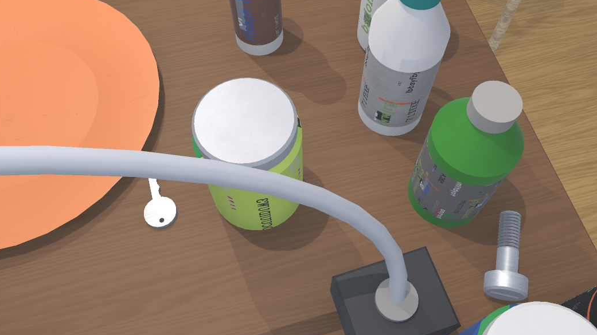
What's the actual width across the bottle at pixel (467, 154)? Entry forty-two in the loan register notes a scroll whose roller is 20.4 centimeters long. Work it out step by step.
Distance from the camera ~ 35.0 cm
Endpoints: (432, 124), (503, 180)
Span in the image = sqrt((503 - 432)**2 + (180 - 124)**2) = 90 px
Focal length ~ 530 px
True span = distance from the camera * span in the image / focal length = 35.0 * 90 / 530 = 5.9 cm
